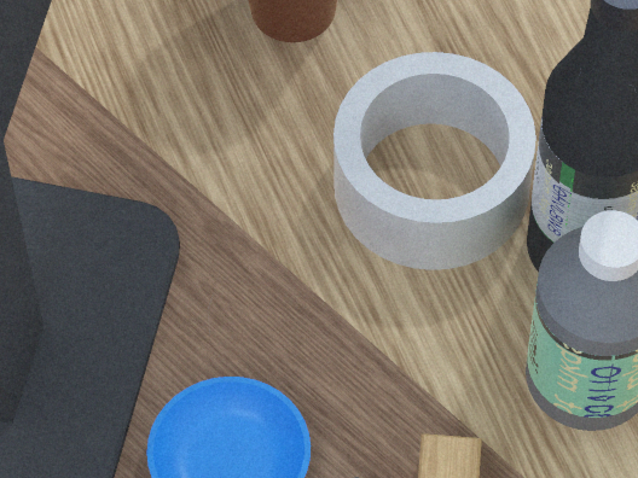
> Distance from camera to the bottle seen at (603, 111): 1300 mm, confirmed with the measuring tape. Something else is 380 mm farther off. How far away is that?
Going by the figure you gave, it's 1680 mm.
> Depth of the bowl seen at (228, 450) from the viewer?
Depth: 1397 mm.
